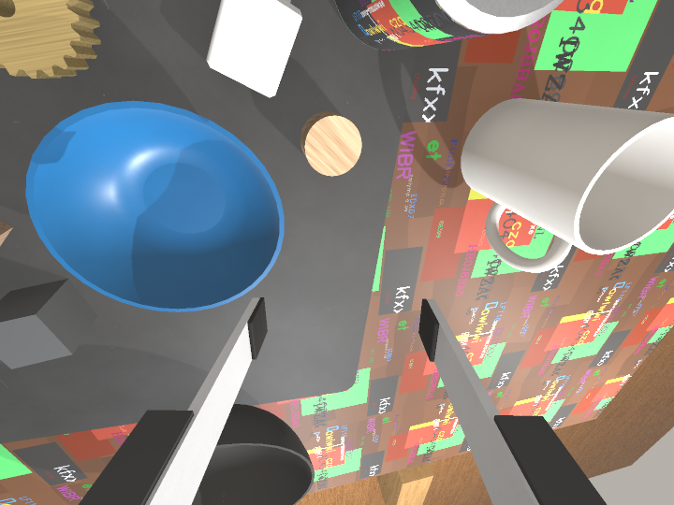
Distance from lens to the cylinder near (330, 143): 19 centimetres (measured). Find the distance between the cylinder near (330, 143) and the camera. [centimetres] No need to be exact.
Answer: 19 centimetres
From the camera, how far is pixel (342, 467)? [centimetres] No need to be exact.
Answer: 48 centimetres
